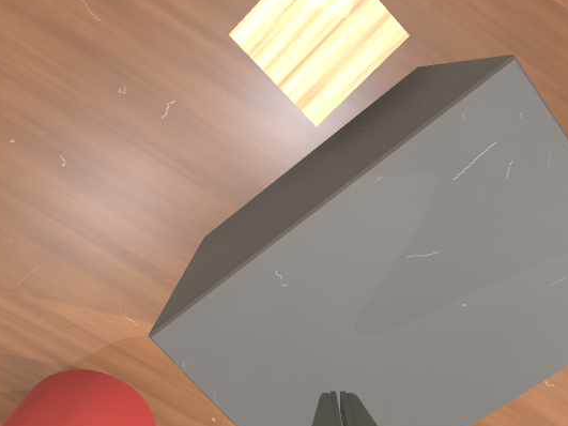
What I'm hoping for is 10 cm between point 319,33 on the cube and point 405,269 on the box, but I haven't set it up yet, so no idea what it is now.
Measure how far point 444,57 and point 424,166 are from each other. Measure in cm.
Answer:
Approximately 9.4 centimeters.
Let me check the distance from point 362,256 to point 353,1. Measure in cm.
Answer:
Around 8 centimeters.
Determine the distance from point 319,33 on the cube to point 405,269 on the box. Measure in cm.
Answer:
I get 7.8 centimeters.
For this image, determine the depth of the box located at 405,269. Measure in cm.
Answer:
The camera is 11.9 centimeters from the box located at 405,269.
